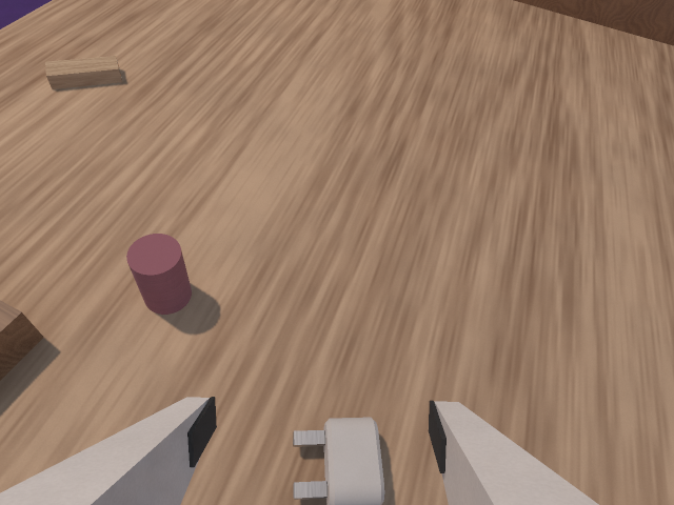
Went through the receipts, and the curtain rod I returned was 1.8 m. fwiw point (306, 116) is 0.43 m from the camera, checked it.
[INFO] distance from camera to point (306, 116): 0.43 m
